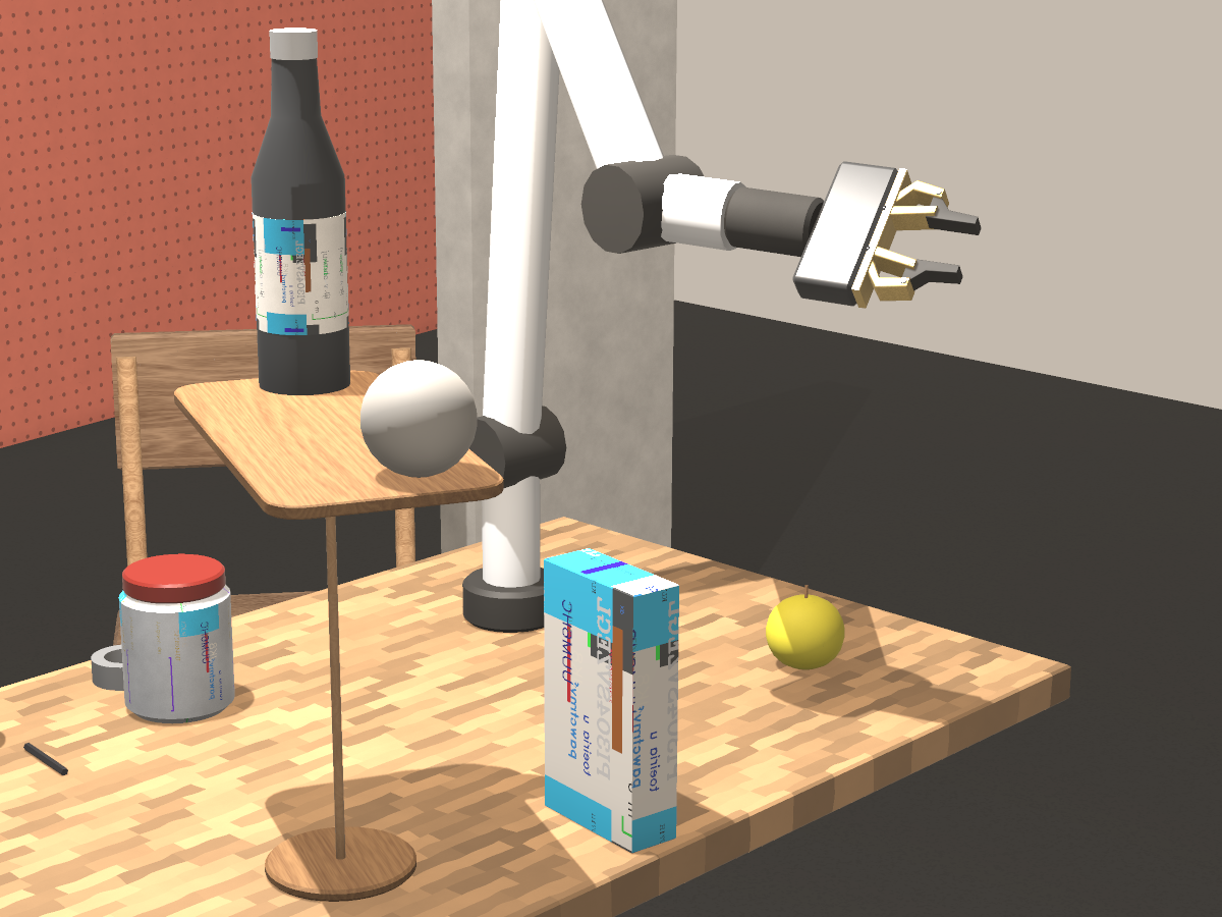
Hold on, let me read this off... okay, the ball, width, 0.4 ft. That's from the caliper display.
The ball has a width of 0.4 ft.
